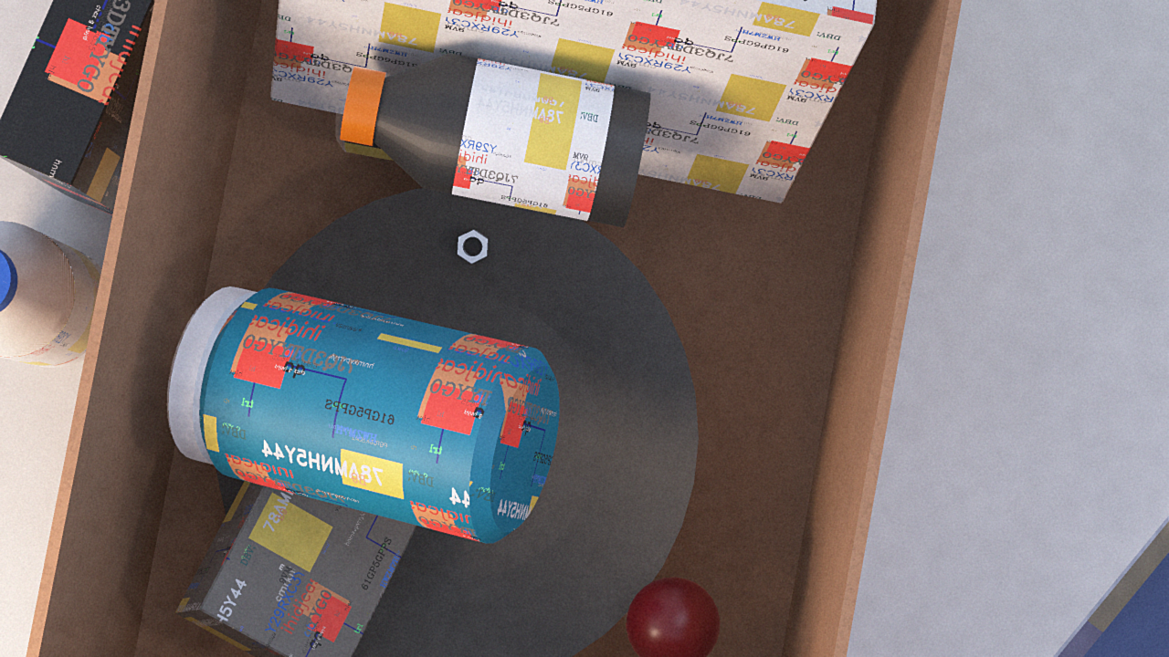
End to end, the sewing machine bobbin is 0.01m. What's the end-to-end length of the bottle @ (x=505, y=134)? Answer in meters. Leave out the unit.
0.119
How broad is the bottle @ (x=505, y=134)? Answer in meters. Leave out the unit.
0.055
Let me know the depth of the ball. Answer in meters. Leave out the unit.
1.053
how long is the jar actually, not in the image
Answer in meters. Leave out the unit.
0.156
